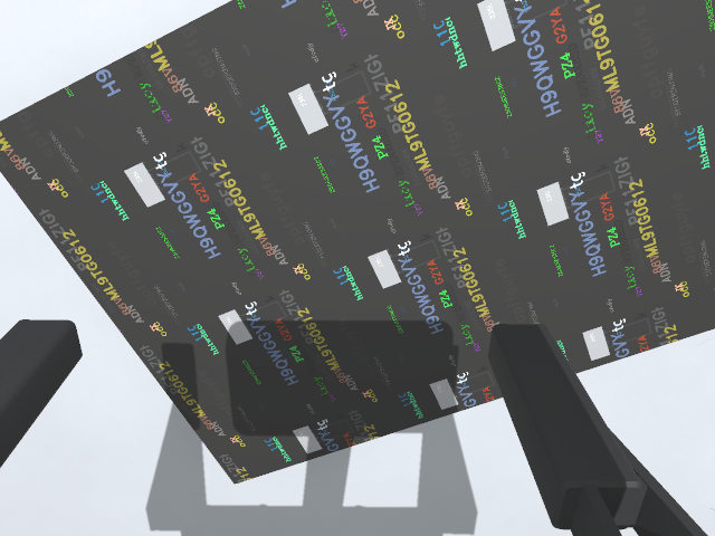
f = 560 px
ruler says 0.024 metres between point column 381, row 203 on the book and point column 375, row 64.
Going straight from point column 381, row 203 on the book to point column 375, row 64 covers 0.024 metres.
